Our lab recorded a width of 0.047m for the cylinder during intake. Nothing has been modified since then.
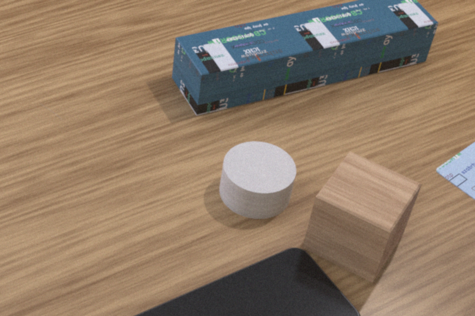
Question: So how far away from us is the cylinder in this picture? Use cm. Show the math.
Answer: Real size ~ 4.7 cm (from the question)
Endpoints: (221, 173), (292, 187)
Size in the image = sqrt((292 - 221)**2 + (187 - 173)**2) = 72 px
Focal length ~ 960 px
Distance from the camera = focal length * real size / size in the image = 960 * 4.7 / 72 = 62.7 cm
